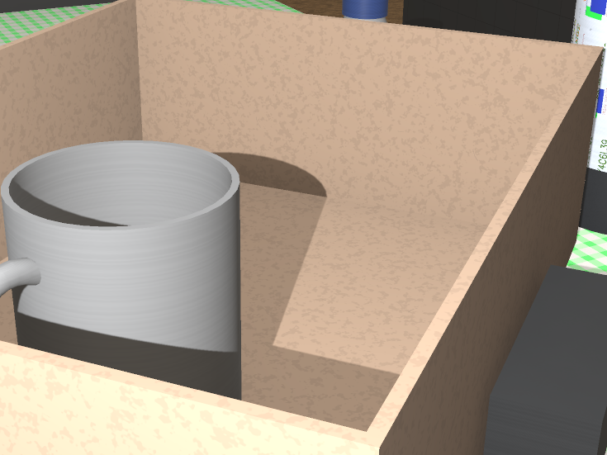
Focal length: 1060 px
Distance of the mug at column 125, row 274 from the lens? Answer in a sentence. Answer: I'd estimate 37.5 centimetres.
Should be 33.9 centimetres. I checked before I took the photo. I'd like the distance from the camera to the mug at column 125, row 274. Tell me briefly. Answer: Based on your figure, 33.9 centimetres.
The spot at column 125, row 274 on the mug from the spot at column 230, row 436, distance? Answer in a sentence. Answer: I get 11.1 centimetres.
